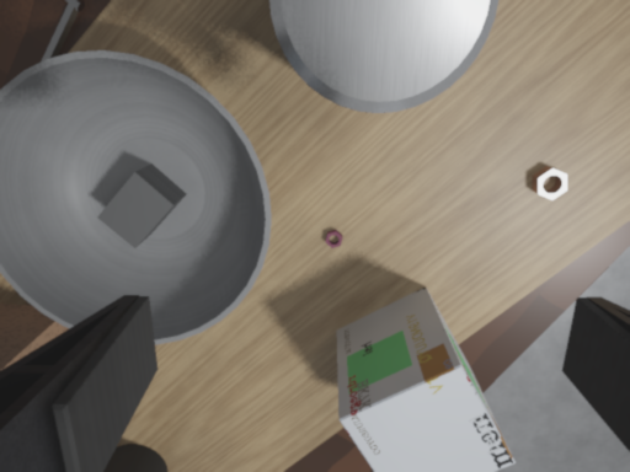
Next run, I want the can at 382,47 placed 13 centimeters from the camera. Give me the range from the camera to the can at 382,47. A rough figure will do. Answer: 15 centimeters
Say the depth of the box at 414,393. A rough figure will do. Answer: 22 centimeters
